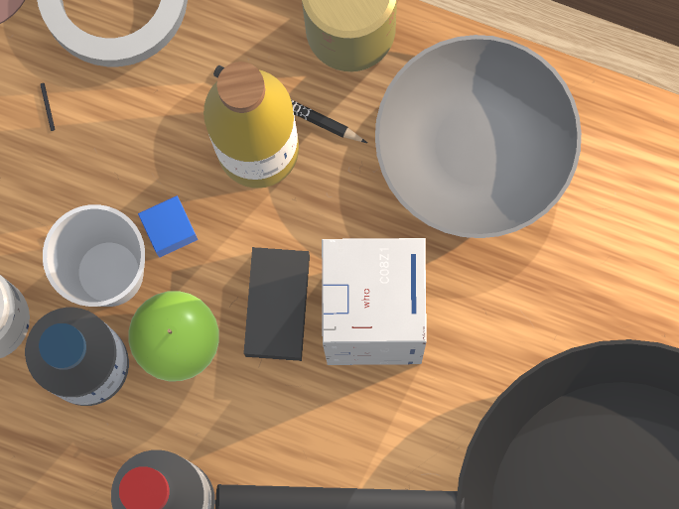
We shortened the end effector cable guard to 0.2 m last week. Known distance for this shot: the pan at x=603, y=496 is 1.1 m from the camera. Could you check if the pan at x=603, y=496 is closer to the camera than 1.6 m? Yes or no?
Yes
